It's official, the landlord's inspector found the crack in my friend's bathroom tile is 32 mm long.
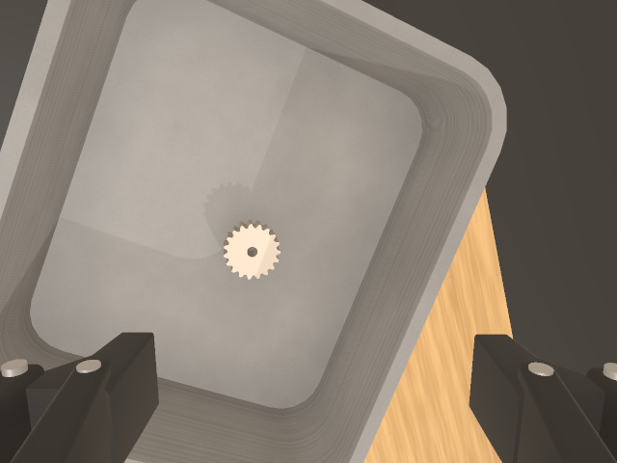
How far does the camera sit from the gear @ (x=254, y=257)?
241 mm

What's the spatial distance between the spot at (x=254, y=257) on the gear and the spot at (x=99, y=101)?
108 mm

